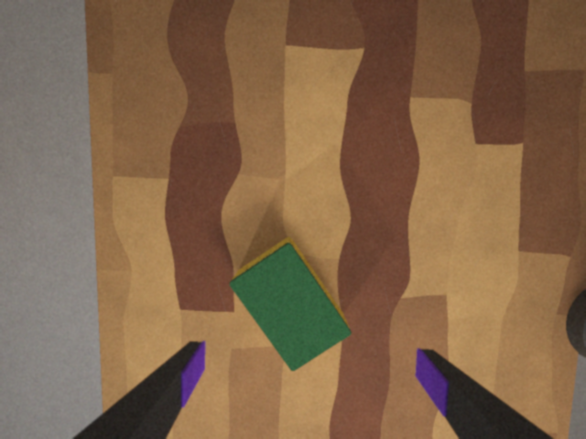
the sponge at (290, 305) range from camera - 24 centimeters
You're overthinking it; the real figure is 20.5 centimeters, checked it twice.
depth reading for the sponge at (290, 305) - 20.5 centimeters
